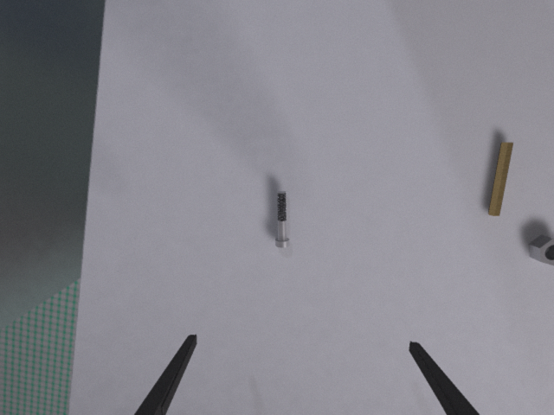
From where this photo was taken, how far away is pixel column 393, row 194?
17.9cm

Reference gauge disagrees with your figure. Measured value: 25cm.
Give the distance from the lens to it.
25cm

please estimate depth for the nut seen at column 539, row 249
24.5cm

